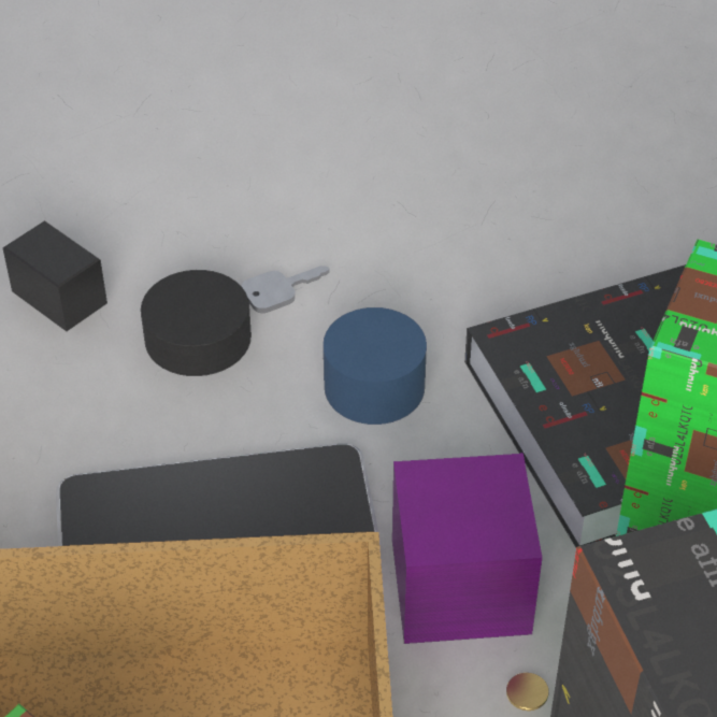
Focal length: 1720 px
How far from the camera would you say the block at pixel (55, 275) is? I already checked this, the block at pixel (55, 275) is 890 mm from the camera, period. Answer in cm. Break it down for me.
Distance ≈ 89.0 cm (given)
There's nothing to calculate: the depth is 89.0 cm.
